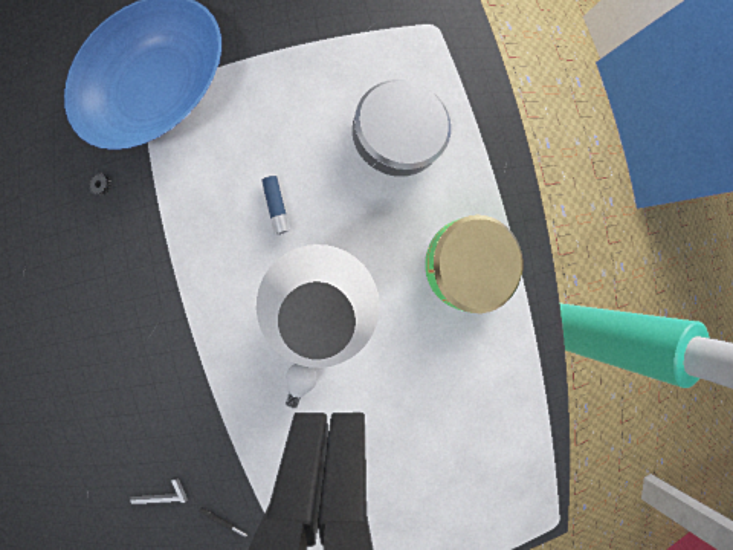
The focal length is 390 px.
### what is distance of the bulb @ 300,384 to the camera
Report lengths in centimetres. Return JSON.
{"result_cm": 30.9}

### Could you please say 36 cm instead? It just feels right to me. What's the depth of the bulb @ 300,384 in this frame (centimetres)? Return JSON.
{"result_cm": 30.9}

